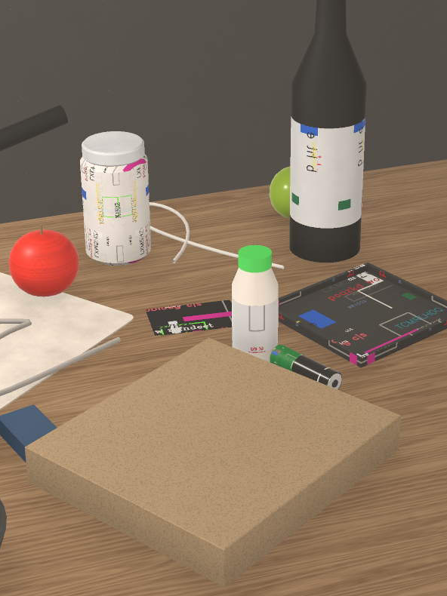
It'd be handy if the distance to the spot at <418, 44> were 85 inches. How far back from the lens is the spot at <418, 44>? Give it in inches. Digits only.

76.6

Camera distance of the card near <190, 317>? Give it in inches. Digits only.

52.7

